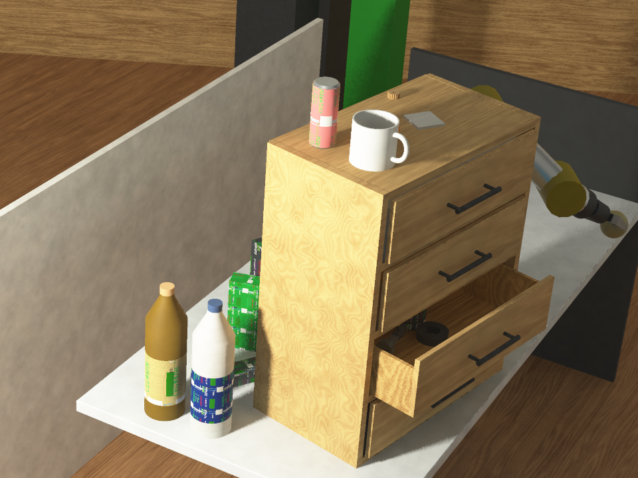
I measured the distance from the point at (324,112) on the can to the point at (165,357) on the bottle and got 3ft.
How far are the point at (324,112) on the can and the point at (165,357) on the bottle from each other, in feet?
3ft.

